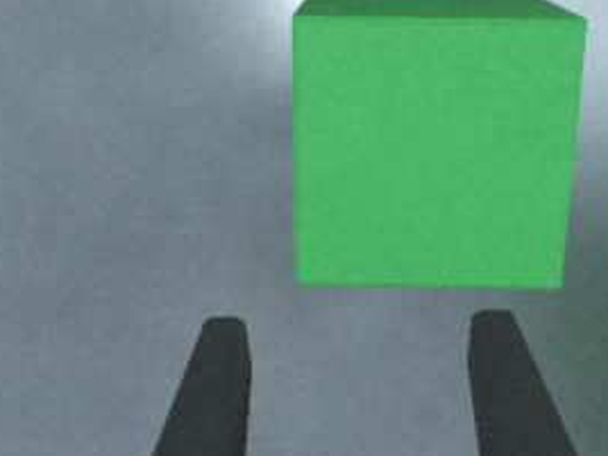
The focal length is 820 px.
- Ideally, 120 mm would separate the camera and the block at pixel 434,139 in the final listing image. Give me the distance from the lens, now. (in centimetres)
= 14.5
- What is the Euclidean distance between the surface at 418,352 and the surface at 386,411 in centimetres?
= 2
